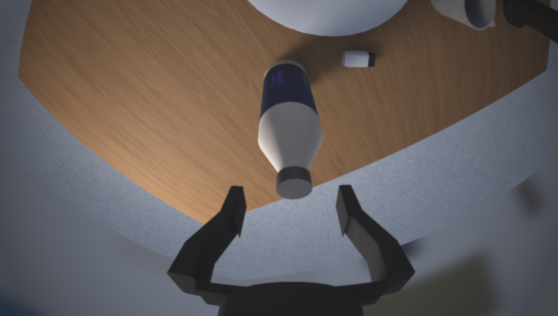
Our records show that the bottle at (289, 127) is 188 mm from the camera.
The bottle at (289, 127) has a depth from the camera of 188 mm.
